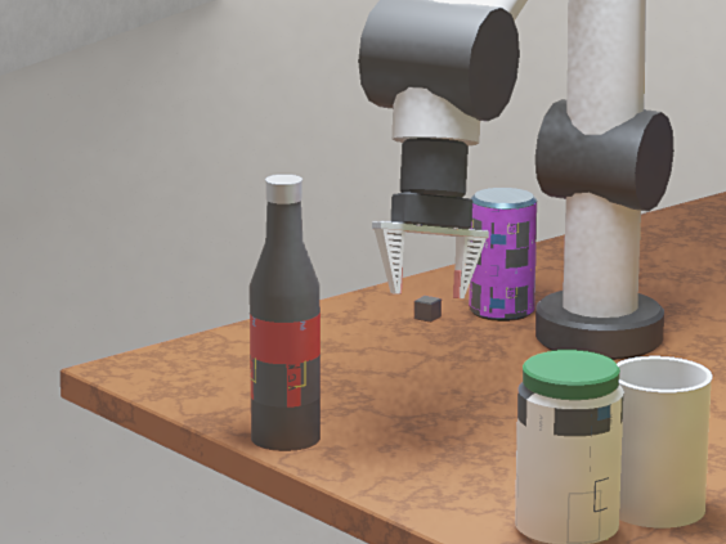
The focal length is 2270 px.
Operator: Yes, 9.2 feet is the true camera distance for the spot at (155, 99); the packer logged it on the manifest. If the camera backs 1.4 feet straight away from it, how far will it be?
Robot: Going by the figure you gave, it's 10.6 feet.
